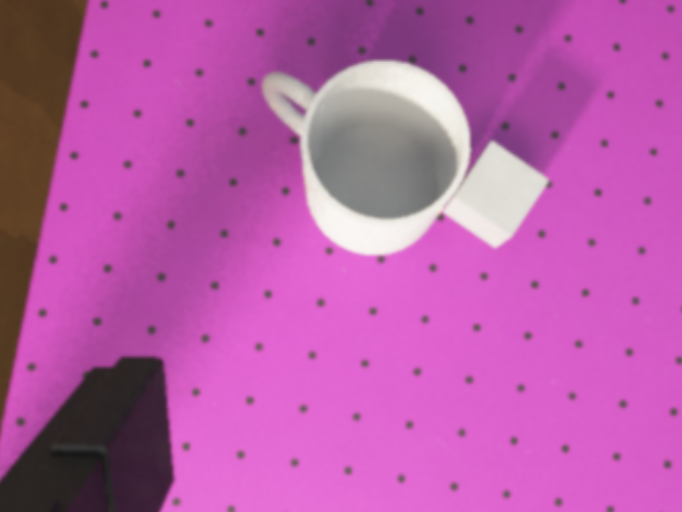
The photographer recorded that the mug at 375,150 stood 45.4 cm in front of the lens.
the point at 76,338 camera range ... 43.7 cm
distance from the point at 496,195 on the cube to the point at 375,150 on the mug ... 8.4 cm
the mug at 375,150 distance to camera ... 45.4 cm
